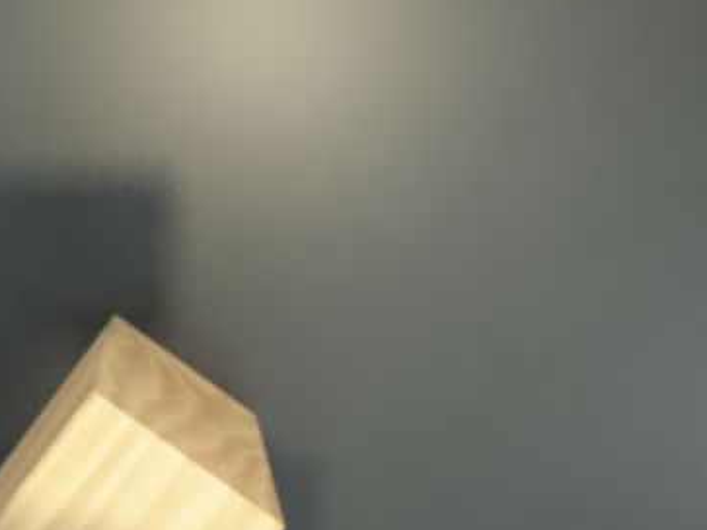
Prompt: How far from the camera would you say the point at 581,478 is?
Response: ~240 millimeters

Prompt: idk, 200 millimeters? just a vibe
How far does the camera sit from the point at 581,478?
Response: ~240 millimeters

